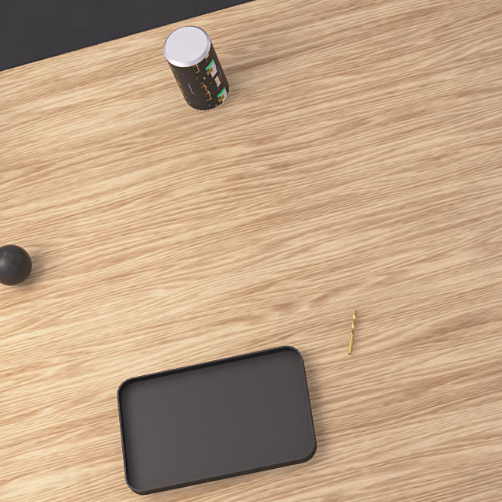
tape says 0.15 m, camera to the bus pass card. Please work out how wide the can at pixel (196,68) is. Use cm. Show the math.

Distance from the camera ≈ 221.6 cm
Endpoints: (175, 77), (217, 59)
Span in the image = sqrt((217 - 175)^2 + (77 - 59)^2) = 46 px
Focal length ≈ 1620 px
Real span = distance from the camera * span in the image / focal length = 221.6 * 46 / 1620 = 6.3 cm
